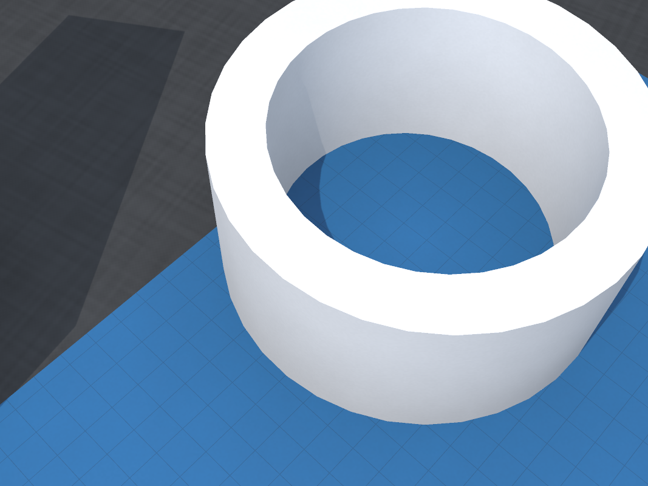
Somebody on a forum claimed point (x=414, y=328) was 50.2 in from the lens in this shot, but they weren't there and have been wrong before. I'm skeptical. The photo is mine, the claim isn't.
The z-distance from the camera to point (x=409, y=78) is 9.1 in.
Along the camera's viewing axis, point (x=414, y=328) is 6.4 in out.
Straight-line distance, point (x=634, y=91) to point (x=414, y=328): 3.2 in.
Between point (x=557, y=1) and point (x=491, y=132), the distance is 2.9 in.
